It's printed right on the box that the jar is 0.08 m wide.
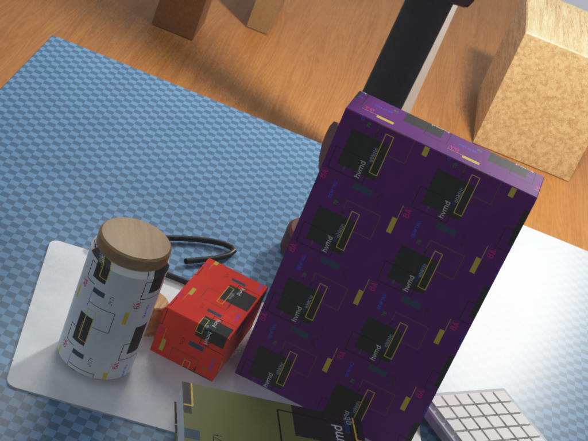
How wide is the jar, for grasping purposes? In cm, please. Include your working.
True size ≈ 8.0 cm, as given
There's nothing to calculate: the width is 8.0 cm.
